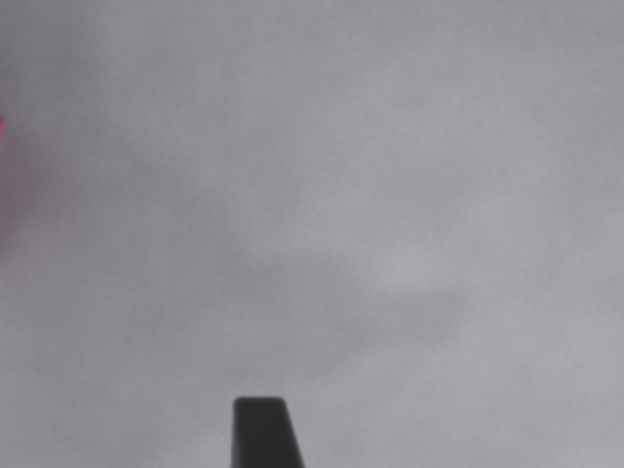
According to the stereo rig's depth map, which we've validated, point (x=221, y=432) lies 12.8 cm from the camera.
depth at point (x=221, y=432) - 12.8 cm
